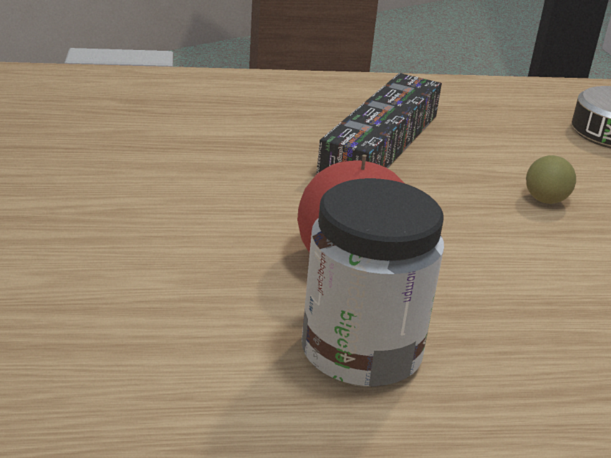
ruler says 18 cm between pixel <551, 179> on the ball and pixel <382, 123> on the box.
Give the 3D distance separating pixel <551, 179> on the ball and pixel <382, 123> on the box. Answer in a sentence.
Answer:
It comes to 18 cm.
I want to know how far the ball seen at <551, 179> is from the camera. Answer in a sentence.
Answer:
That's 82.8 cm.
